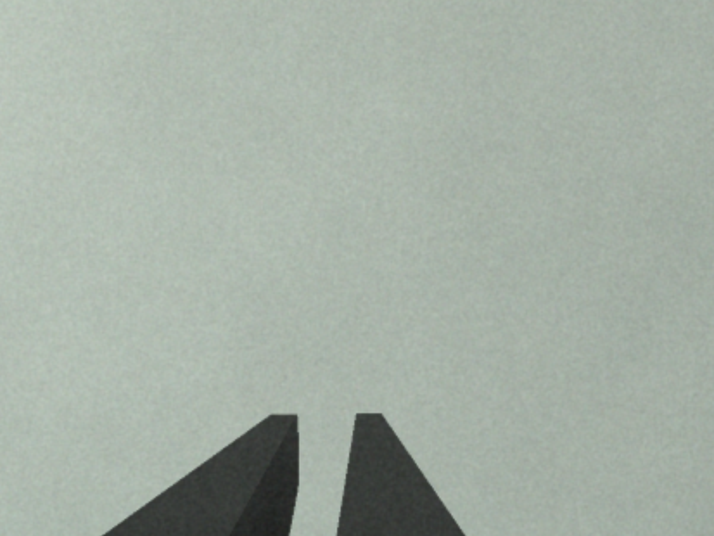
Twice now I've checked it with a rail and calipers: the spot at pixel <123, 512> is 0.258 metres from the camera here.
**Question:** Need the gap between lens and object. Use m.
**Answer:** 0.258

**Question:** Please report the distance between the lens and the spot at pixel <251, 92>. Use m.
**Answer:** 0.236

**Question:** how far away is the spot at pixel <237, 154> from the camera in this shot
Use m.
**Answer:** 0.239

